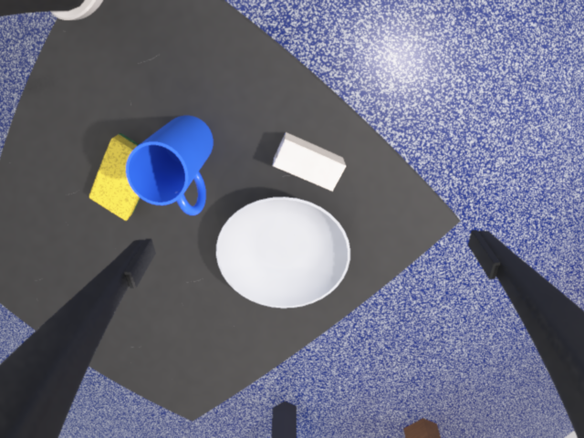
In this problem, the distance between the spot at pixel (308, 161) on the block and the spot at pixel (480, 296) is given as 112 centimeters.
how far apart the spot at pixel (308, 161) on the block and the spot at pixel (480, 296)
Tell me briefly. From what you told me, 112 centimeters.
